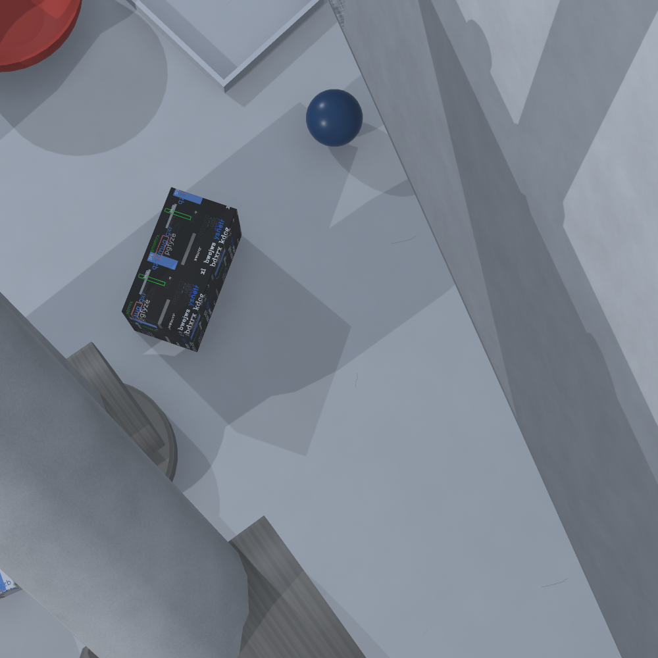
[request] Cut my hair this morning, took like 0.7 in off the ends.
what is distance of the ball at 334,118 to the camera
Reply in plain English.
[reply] About 43.4 in from the camera.
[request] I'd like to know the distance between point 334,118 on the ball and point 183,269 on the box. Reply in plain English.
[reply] About 8.4 in.
